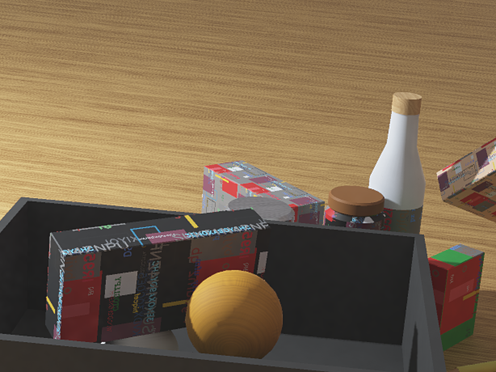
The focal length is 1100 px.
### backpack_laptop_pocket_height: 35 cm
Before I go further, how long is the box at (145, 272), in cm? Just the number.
19

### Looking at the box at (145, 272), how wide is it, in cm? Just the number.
10

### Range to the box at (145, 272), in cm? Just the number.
91

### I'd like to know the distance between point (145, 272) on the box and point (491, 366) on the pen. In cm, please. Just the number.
37

